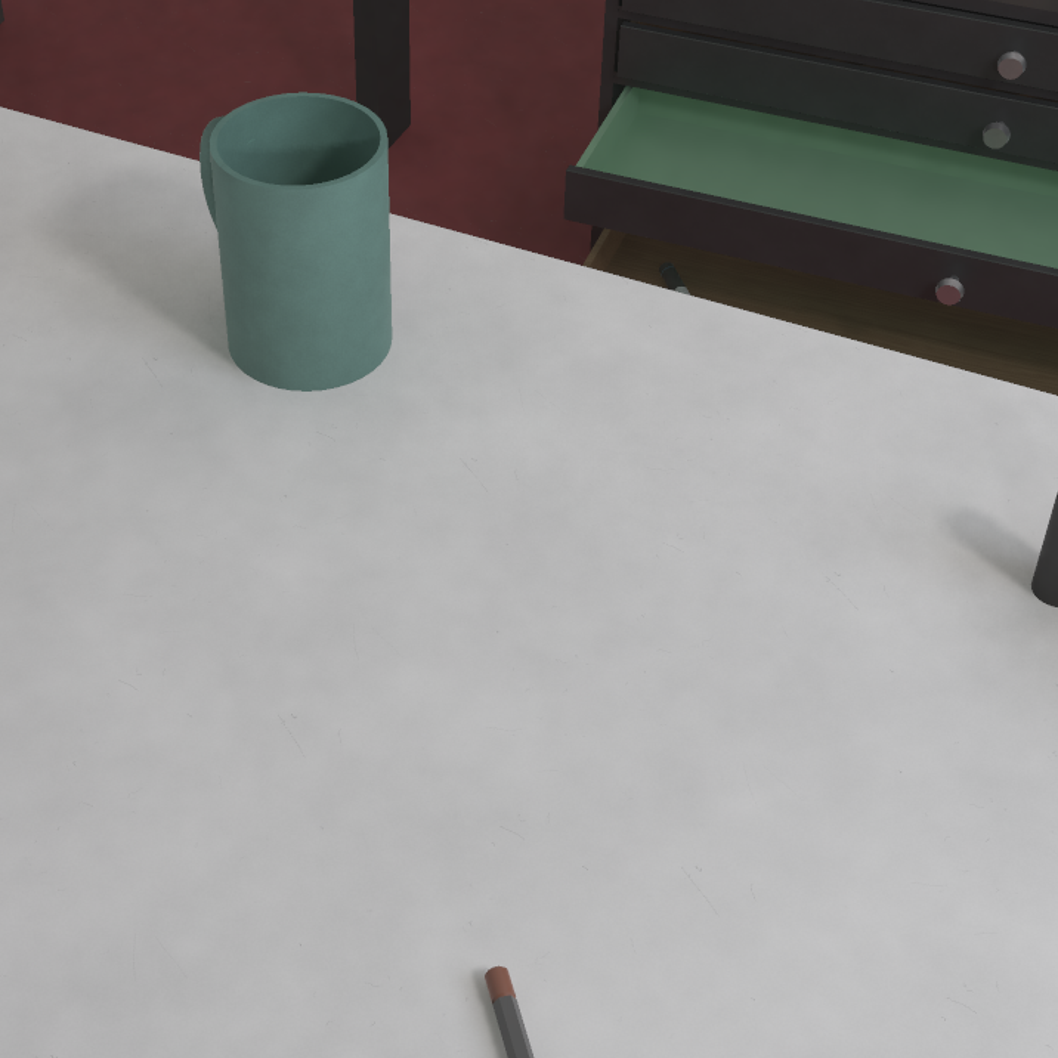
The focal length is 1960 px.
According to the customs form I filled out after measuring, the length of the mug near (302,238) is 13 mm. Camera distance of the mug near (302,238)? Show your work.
13 mm can't be right, so I'll go by the picture.
Actual size ~ 13.0 cm
Edge pixels: (292, 93), (299, 390)
Size in the image = sqrt((299 - 292)**2 + (390 - 93)**2) = 297 px
Distance = focal length * actual size / size in the image = 1960 * 13.0 / 297 = 85.8 cm
